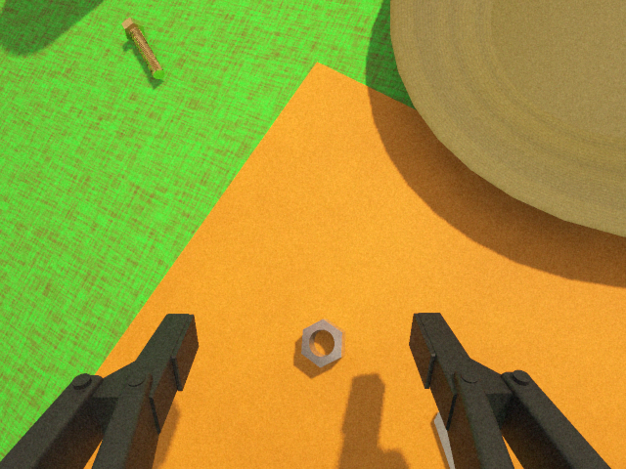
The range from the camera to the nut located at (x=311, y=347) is 0.18 m.
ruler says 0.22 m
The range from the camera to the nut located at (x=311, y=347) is 0.22 m.
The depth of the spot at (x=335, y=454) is 0.21 m.
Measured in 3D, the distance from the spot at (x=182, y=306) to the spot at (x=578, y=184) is 0.24 m.
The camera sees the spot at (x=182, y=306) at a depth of 0.26 m.
